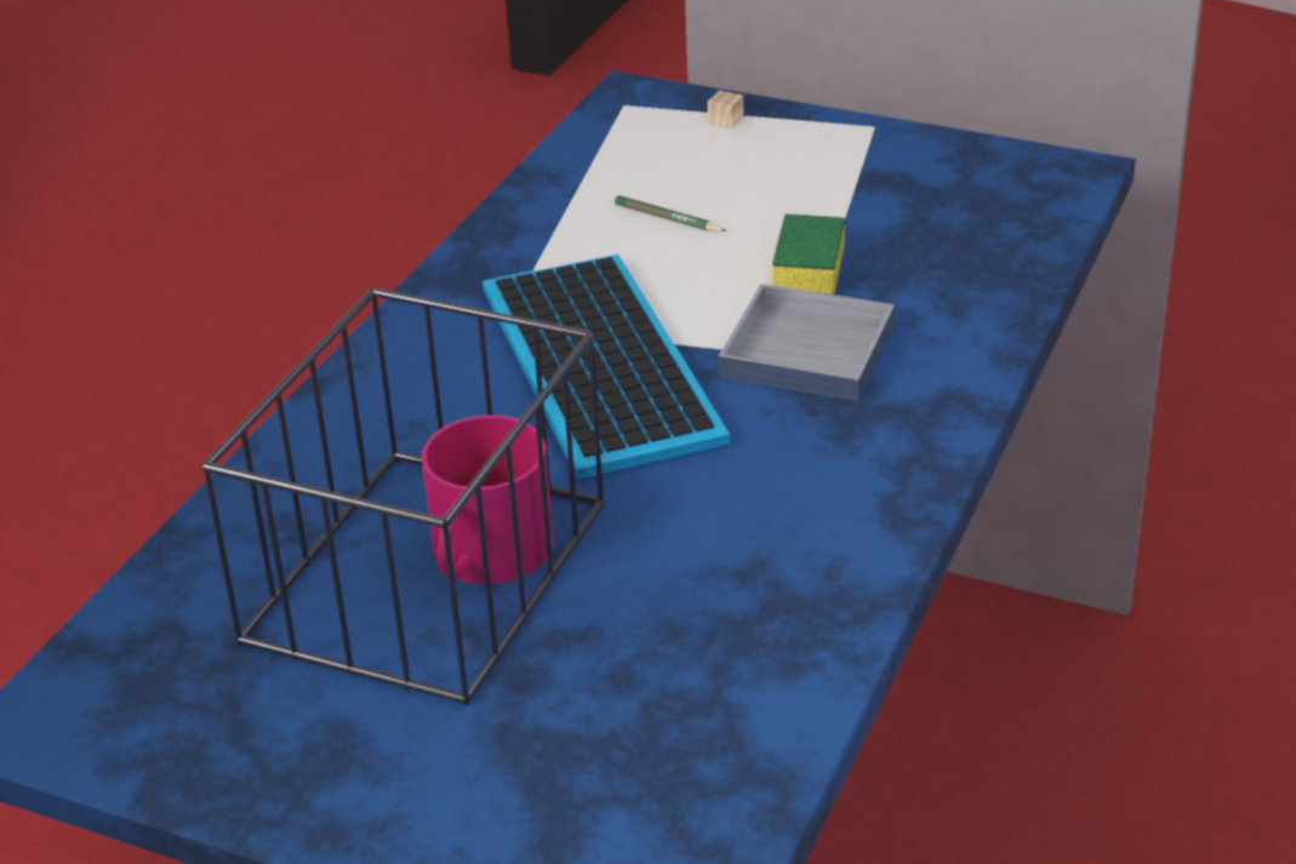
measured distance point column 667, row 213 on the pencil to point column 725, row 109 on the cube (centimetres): 20
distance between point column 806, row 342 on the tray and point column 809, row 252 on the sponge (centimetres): 11
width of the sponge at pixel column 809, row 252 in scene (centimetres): 6
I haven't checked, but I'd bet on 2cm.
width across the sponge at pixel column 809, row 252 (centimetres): 6
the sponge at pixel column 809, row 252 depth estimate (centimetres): 188
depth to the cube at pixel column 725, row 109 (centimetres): 214
